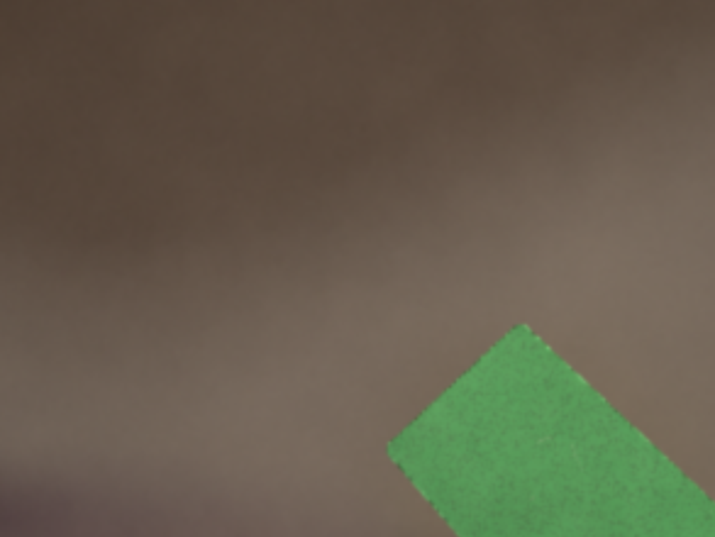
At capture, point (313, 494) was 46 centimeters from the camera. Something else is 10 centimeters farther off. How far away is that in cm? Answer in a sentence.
It works out to 56 centimeters.

